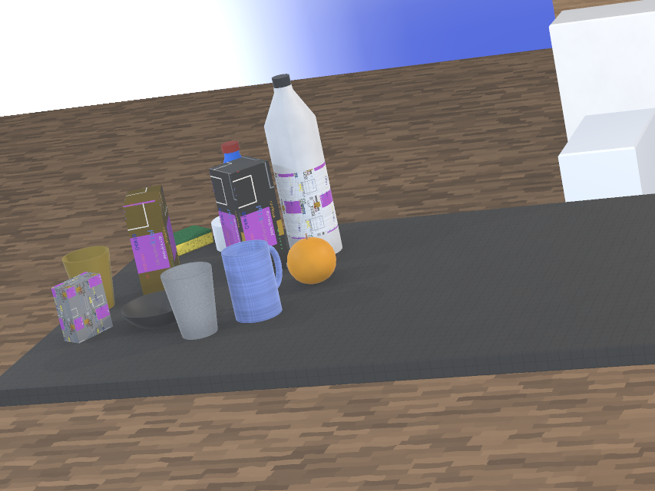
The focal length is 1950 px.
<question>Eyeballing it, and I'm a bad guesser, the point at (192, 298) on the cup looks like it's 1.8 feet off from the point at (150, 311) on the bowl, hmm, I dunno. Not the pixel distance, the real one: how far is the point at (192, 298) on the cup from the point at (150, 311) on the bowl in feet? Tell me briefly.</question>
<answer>Around 0.6 feet.</answer>
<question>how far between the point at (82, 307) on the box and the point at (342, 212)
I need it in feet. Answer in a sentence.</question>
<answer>I'd say 9.8 feet.</answer>
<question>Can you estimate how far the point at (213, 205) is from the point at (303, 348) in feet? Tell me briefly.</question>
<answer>Approximately 11.7 feet.</answer>
